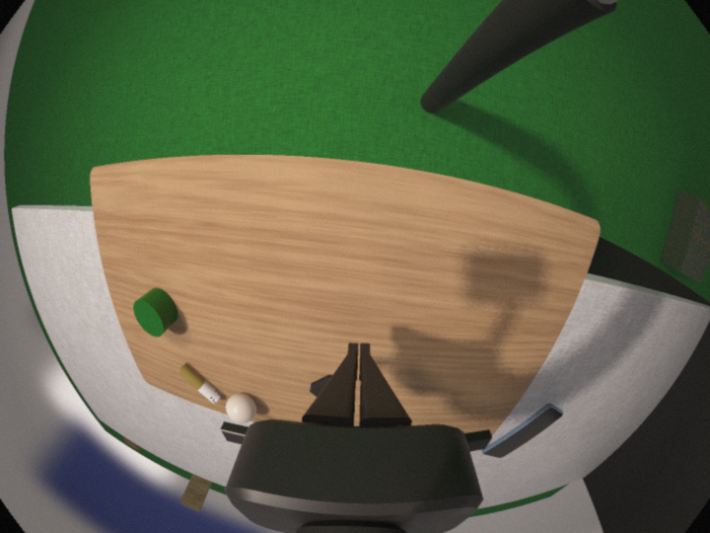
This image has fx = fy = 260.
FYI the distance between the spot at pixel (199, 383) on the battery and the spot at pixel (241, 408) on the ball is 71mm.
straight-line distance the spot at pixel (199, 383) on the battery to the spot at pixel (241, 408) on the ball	71mm
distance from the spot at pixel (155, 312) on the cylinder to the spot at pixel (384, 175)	265mm
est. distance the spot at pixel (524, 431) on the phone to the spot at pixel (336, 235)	419mm
